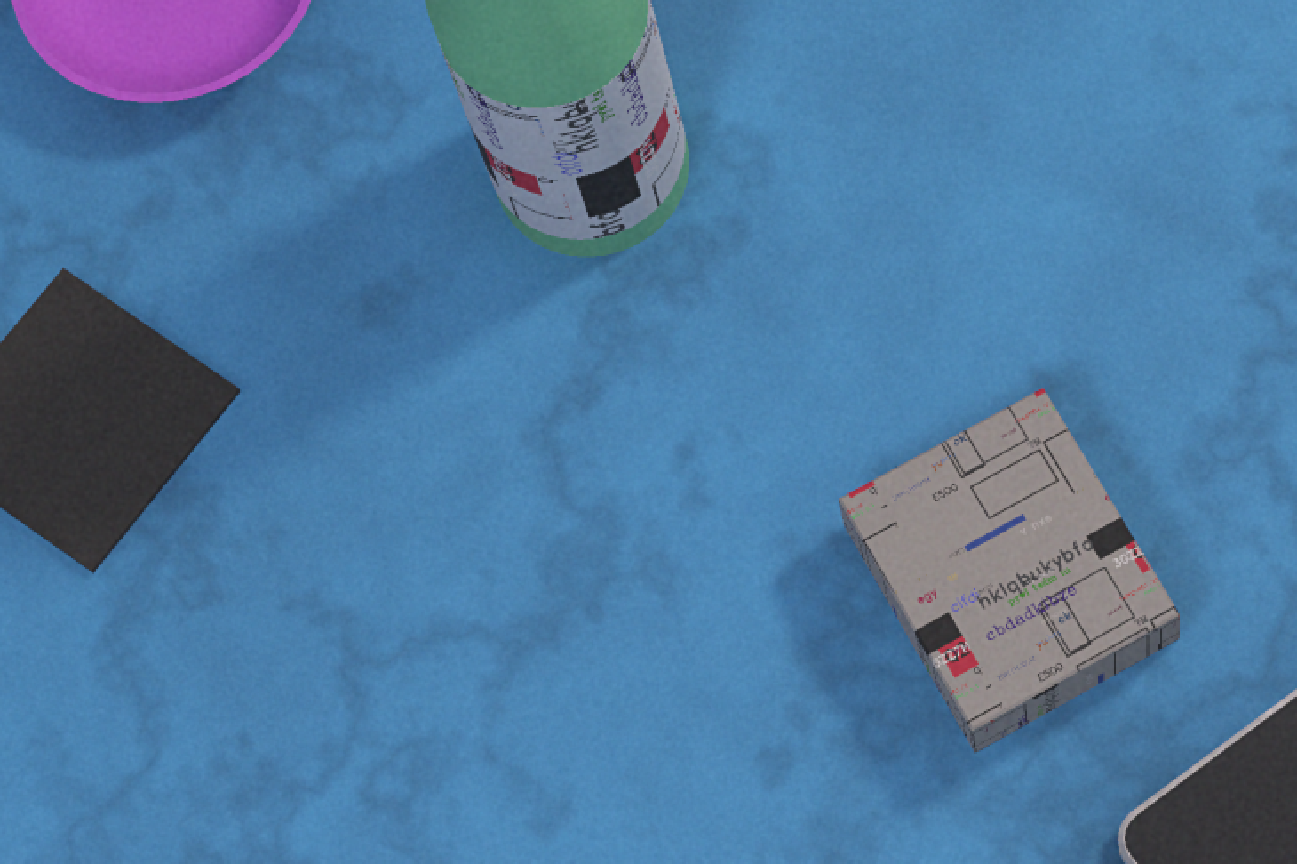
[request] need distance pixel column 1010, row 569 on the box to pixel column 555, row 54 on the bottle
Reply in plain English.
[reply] Around 8.1 inches, point to point.
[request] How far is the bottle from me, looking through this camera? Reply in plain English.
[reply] The bottle sits about 45 inches away.
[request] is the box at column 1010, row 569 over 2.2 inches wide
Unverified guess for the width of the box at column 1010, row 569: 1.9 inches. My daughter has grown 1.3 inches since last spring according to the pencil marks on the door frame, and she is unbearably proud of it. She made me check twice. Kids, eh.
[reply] Yes.
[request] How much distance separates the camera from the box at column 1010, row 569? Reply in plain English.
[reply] Around 47.4 inches.
